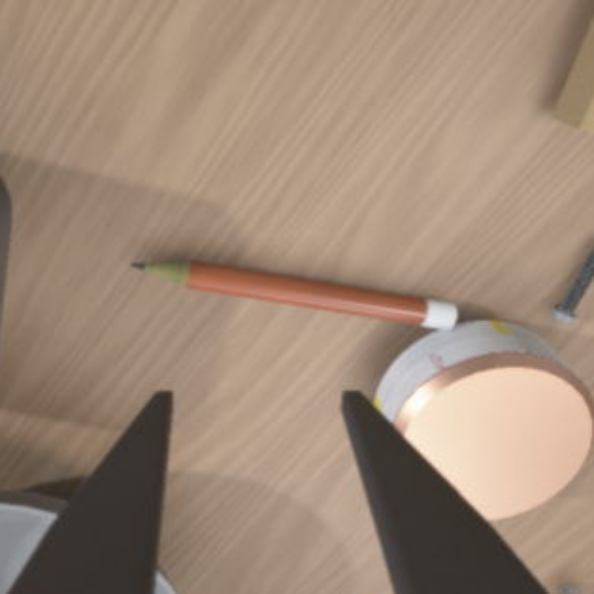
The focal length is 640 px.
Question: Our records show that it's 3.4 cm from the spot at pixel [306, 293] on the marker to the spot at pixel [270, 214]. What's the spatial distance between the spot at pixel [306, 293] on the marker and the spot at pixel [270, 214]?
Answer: 3.4 cm

